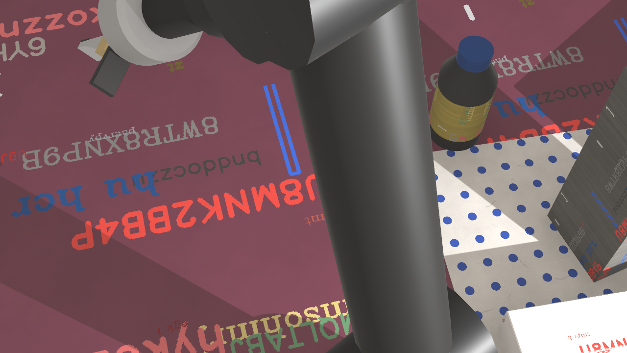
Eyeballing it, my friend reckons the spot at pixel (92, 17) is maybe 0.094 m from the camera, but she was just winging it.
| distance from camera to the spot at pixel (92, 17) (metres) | 0.865 |
